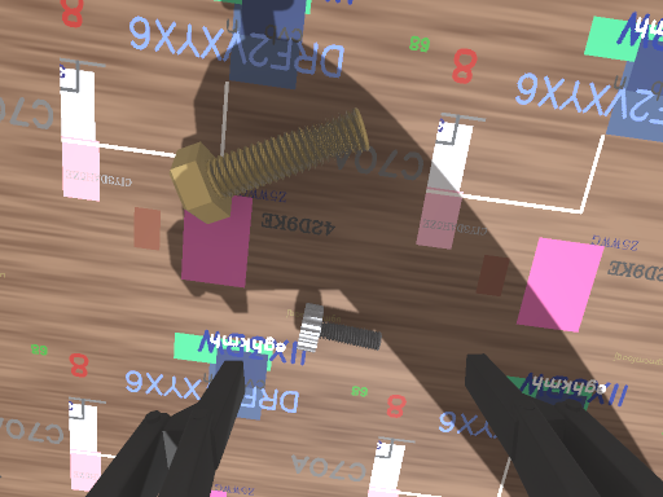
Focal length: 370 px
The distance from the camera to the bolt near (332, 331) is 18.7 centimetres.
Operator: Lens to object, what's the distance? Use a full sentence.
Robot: Relative to the camera, the bolt near (332, 331) sits at a depth of 18.7 centimetres.
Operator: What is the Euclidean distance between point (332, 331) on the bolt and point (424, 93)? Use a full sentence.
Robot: Between point (332, 331) on the bolt and point (424, 93), the distance is 12.5 centimetres.
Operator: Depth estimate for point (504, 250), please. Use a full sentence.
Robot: Point (504, 250) is at a depth of 19.2 centimetres.
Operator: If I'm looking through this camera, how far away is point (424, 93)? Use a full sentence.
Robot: The camera is separated from point (424, 93) by 17.6 centimetres.
